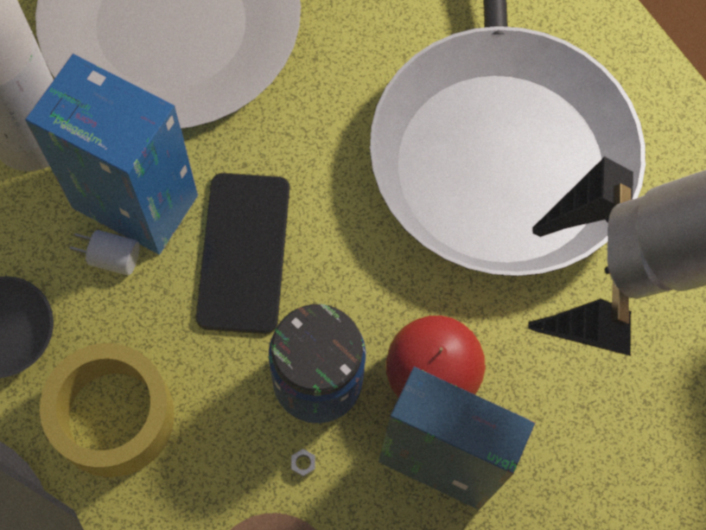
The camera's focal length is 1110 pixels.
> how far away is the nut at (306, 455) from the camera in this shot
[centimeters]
It's roughly 91.7cm from the lens.
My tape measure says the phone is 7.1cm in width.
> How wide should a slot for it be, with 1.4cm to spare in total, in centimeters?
Going by the figure you gave, it's 8.5cm.
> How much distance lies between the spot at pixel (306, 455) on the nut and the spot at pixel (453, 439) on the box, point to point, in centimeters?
It comes to 19.5cm.
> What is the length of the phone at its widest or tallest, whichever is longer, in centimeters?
14.7cm.
